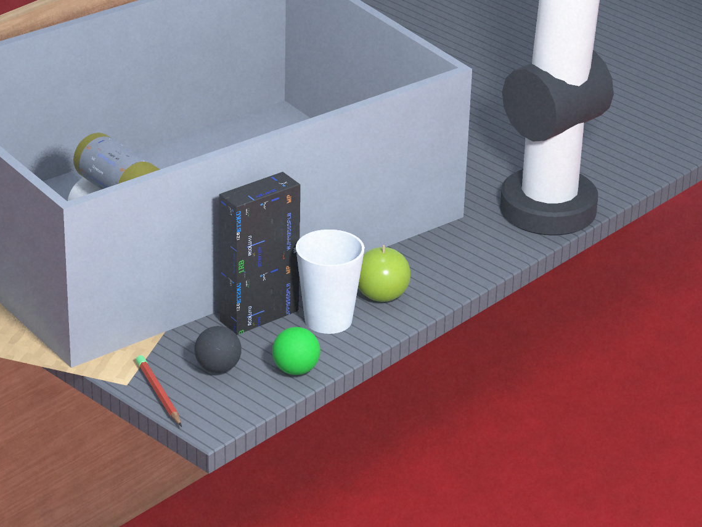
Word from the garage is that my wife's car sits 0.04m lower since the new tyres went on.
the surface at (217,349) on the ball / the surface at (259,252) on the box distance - 0.14m.
